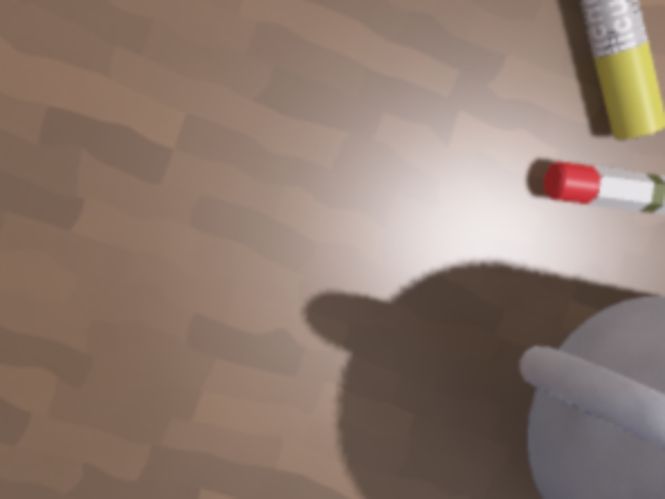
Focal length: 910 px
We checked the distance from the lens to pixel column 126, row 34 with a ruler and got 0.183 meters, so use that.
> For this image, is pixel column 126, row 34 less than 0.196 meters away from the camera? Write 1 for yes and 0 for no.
1
